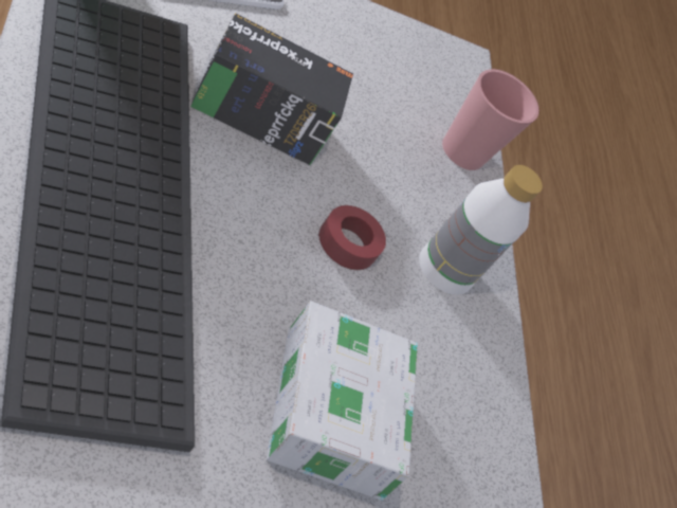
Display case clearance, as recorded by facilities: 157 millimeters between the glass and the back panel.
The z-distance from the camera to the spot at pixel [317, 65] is 980 millimeters.
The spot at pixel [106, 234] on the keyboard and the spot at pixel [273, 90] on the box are 210 millimeters apart.
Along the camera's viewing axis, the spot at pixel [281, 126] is 971 millimeters out.
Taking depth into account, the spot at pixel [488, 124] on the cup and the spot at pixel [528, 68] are 1581 millimeters apart.
